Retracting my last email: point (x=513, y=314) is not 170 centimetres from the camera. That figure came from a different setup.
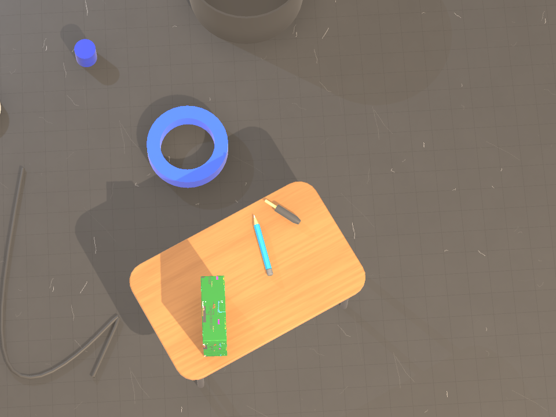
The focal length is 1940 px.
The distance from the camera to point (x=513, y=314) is 264 centimetres.
